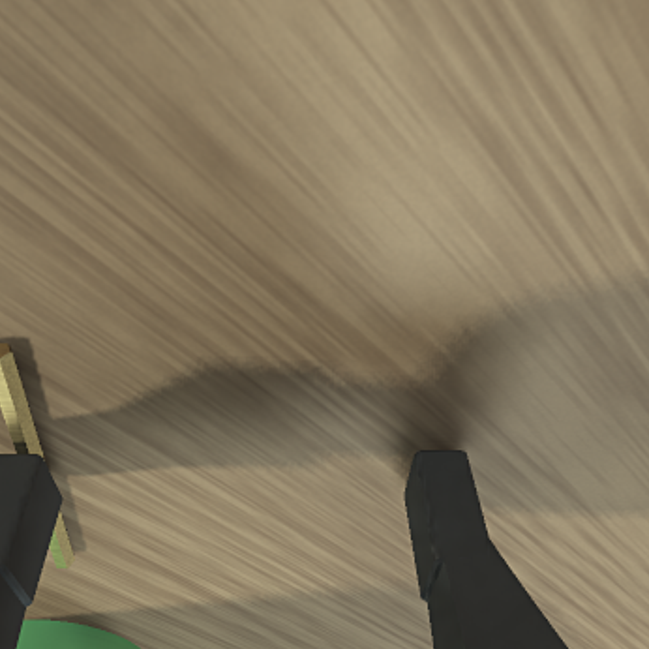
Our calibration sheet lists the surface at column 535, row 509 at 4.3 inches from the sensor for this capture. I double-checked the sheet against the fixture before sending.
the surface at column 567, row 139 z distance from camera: 2.5 inches.
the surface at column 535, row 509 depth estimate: 4.3 inches.
